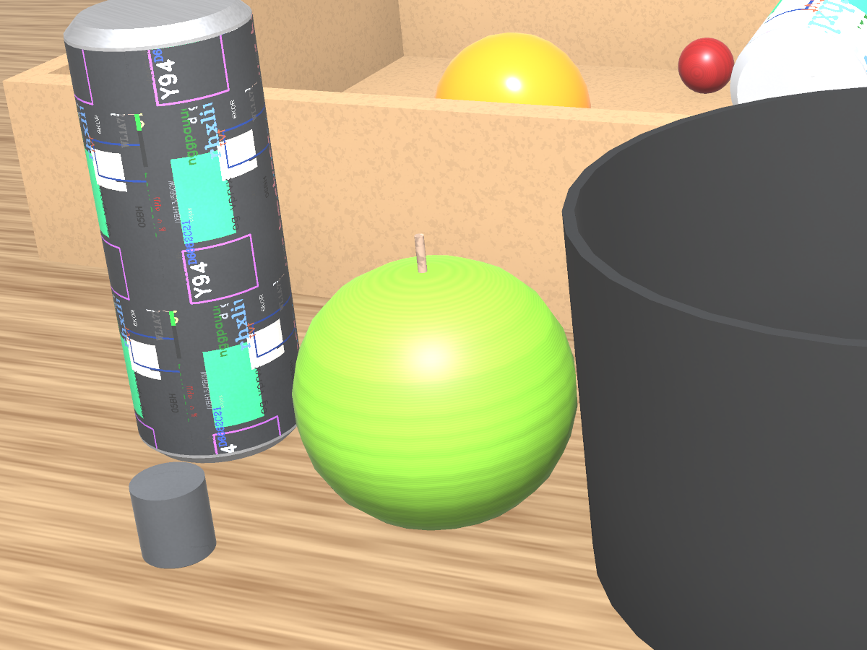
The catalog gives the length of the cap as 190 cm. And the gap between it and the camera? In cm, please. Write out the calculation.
190 cm can't be right, so I'll go by the picture.
Physical span ≈ 2.9 cm
Edge pixels: (163, 463), (183, 567)
Apparent span = sqrt((183 - 163)^2 + (567 - 463)^2) = 106 px
Focal length ≈ 1640 px
Distance from the camera = focal length * physical span / apparent span = 1640 * 2.9 / 106 = 44.9 cm
